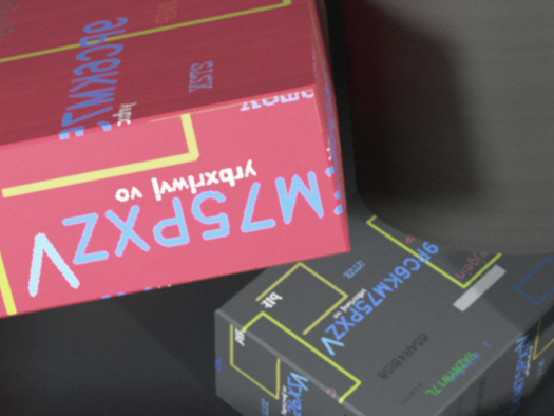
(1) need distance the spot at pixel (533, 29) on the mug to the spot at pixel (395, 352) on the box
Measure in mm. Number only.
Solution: 93
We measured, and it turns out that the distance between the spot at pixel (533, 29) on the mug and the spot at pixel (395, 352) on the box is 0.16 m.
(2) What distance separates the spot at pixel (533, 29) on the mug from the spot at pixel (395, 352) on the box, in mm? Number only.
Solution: 160
